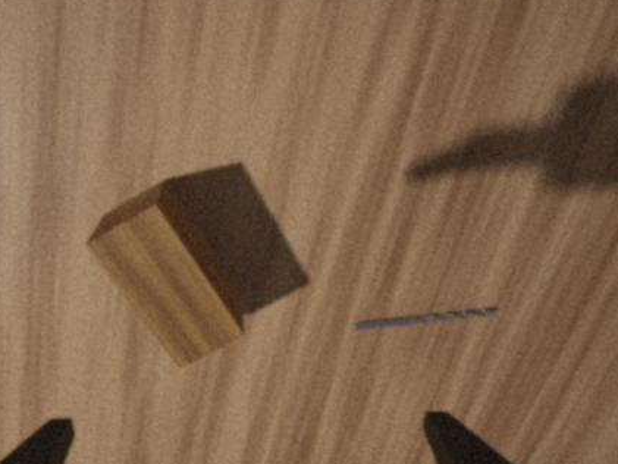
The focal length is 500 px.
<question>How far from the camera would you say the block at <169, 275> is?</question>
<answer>16 centimeters</answer>
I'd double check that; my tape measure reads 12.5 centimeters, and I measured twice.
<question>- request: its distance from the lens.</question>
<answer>12.5 centimeters</answer>
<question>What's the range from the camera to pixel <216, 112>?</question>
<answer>13.5 centimeters</answer>
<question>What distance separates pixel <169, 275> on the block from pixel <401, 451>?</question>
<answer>12 centimeters</answer>
